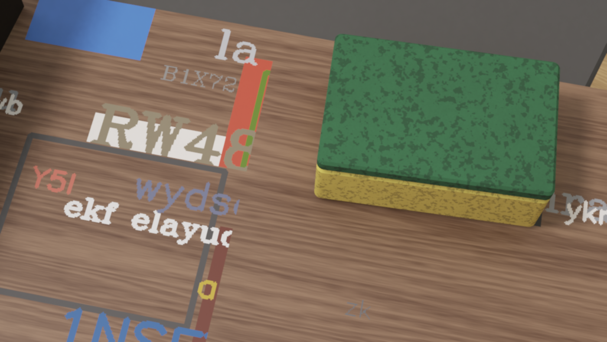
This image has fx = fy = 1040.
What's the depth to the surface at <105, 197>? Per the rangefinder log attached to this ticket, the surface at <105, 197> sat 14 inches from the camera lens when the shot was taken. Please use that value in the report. 14 inches.
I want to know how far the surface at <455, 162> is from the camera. 13 inches.
